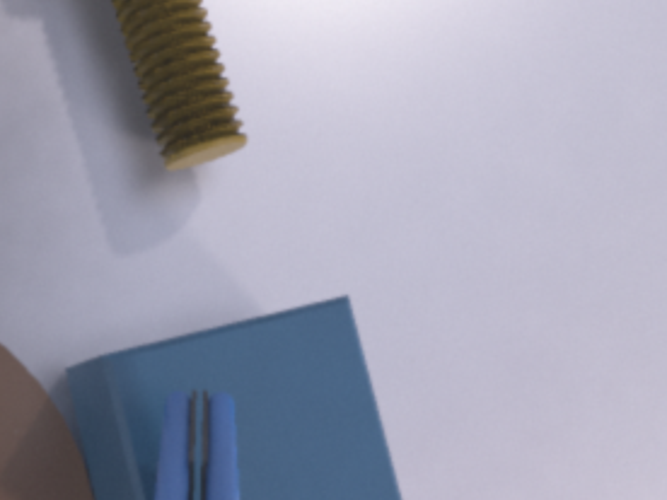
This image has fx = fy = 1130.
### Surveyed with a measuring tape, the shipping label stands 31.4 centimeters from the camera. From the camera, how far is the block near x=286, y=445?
approximately 16.4 centimeters

